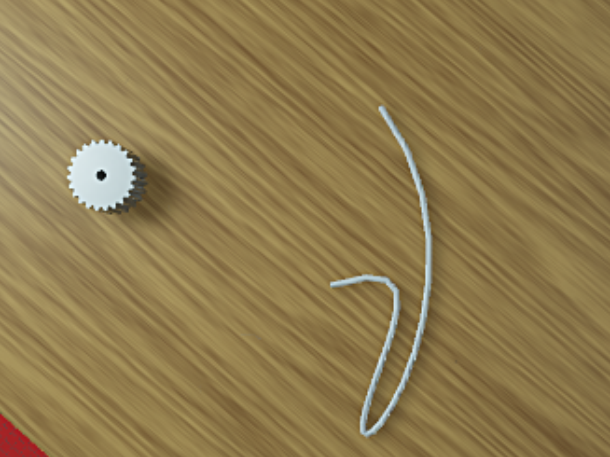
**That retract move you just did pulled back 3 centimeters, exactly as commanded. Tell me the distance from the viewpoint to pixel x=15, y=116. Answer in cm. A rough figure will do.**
roughly 45 centimeters

